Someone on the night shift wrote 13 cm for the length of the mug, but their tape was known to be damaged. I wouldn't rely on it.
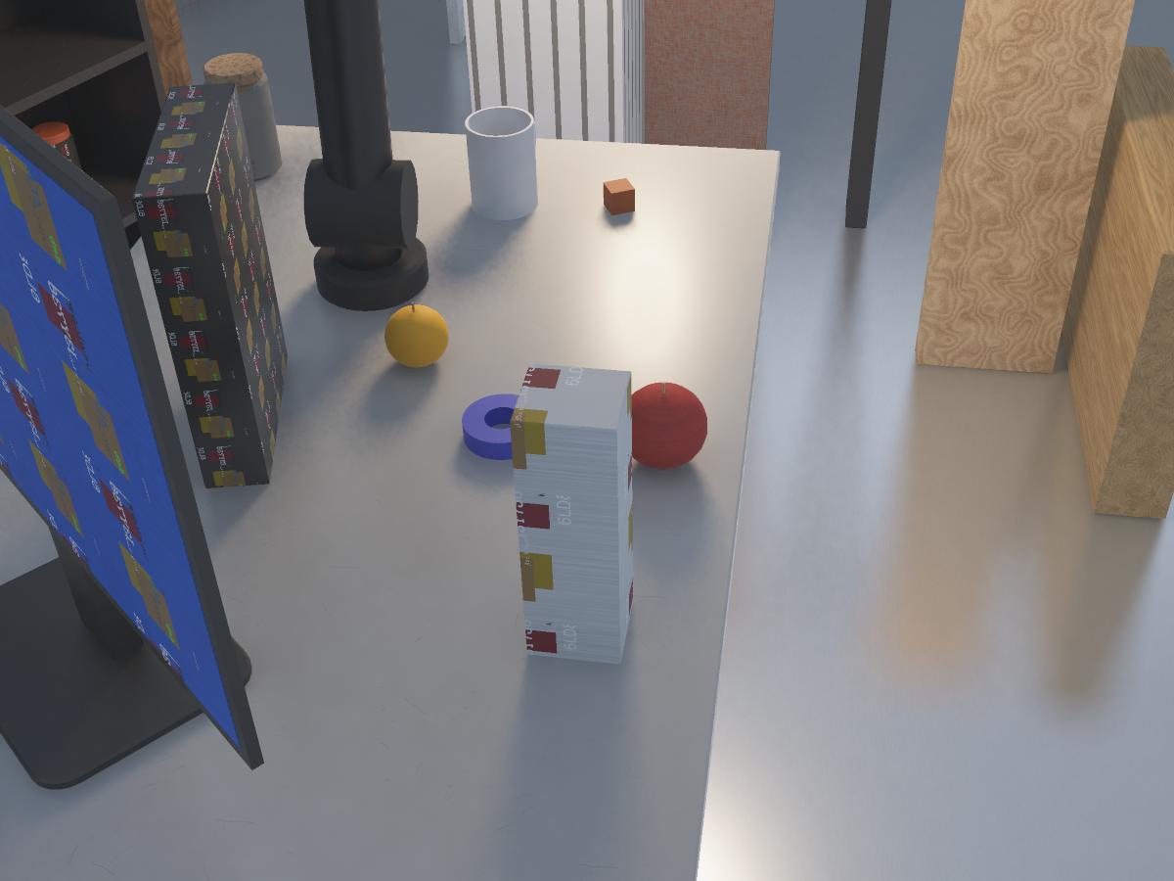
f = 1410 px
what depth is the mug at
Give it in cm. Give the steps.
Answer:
Actual size ≈ 12.6 cm
Endpoints: (499, 106), (503, 219)
Size in pixels = √((503 - 499)² + (219 - 106)²) = 113 px
Depth = focal length × actual size / size in pixels = 1410 × 12.6 / 113 = 157.2 cm
